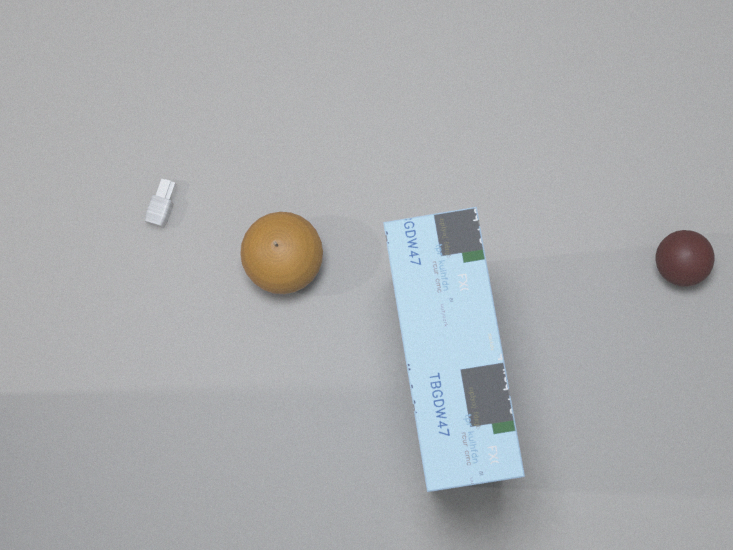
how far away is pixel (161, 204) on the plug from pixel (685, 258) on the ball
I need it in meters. 0.403
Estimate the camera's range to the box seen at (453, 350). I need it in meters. 0.659
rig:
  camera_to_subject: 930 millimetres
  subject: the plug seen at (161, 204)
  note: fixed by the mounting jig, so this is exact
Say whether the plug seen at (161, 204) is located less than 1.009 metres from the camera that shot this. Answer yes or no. yes
